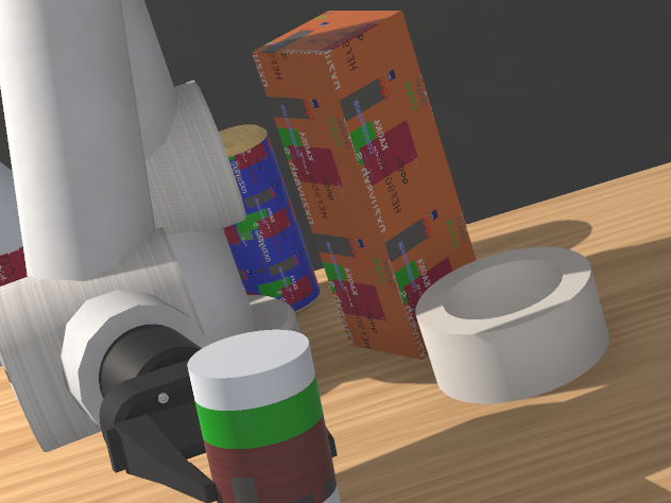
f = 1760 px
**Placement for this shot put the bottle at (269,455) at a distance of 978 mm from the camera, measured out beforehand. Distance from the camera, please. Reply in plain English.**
The bottle at (269,455) has a depth from the camera of 978 mm.

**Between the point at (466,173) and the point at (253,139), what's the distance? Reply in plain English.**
Measured in 3D, the distance from the point at (466,173) to the point at (253,139) is 575 mm.

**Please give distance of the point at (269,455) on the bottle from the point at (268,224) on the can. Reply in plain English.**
As the crow flies, the point at (269,455) on the bottle to the point at (268,224) on the can is 631 mm.

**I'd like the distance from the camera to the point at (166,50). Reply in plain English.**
The point at (166,50) sits 2027 mm from the camera.

